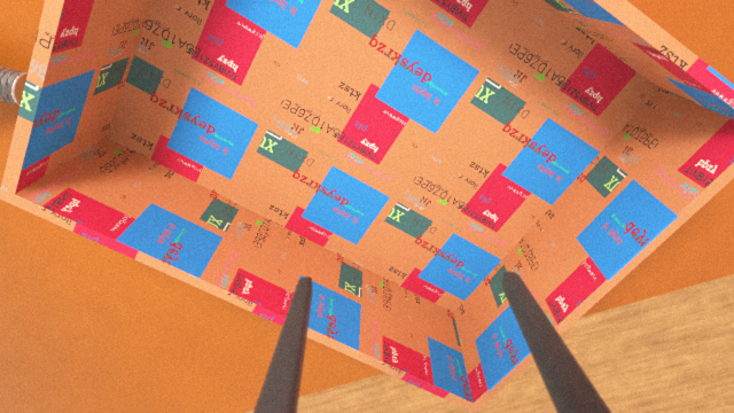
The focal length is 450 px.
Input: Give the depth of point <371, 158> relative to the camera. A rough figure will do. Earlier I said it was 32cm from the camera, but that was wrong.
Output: 25cm
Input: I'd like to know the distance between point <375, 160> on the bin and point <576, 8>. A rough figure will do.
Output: 12cm
